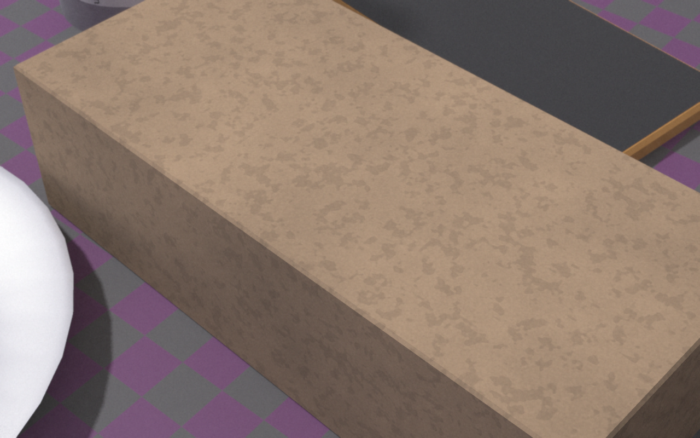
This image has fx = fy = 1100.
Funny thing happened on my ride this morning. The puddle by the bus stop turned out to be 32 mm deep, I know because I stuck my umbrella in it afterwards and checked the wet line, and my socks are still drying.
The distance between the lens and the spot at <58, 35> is 431 mm.
